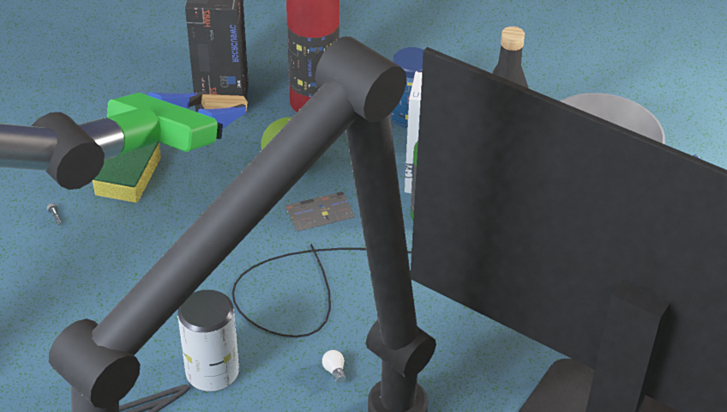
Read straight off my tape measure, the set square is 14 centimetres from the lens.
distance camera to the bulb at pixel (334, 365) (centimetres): 161
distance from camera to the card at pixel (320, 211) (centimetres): 183
